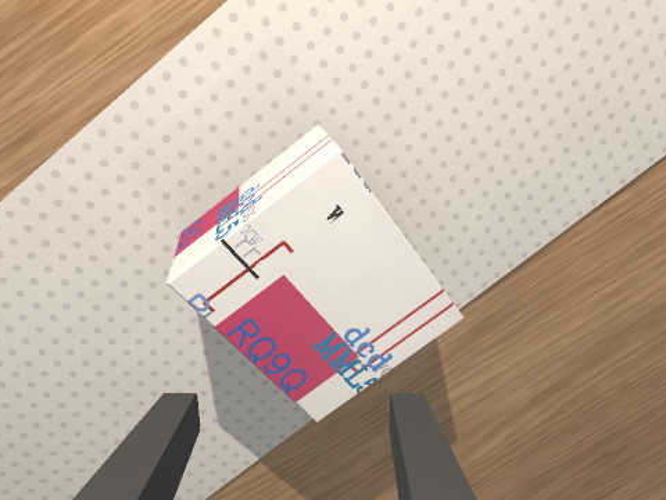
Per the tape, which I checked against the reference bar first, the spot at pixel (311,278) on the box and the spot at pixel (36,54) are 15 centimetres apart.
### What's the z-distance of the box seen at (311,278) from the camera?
approx. 21 centimetres

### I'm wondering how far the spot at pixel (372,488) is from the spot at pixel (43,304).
approx. 24 centimetres

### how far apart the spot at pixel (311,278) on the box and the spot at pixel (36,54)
15 centimetres

